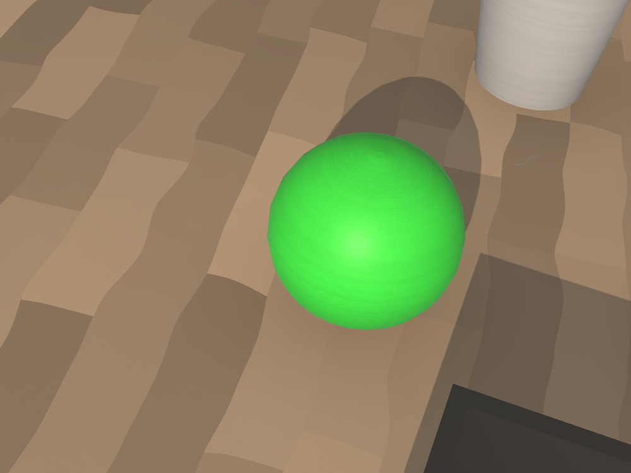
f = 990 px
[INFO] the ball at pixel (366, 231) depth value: 30 centimeters
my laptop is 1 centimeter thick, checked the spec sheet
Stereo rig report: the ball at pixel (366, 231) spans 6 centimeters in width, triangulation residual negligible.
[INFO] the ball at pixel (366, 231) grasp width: 6 centimeters
